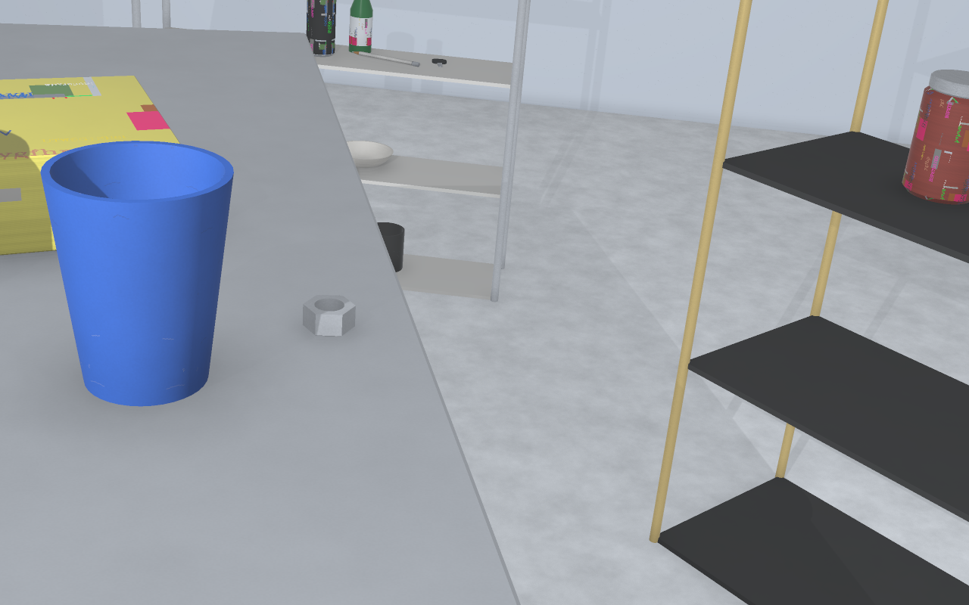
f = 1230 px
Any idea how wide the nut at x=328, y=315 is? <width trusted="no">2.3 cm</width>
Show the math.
Distance ≈ 51.7 cm
Opposite edges: (303, 315), (354, 315)
Apparent span = 354 − 303 = 51 px
True span = distance × apparent span / focal length = 51.7 × 51 / 1230 = 2.1 cm
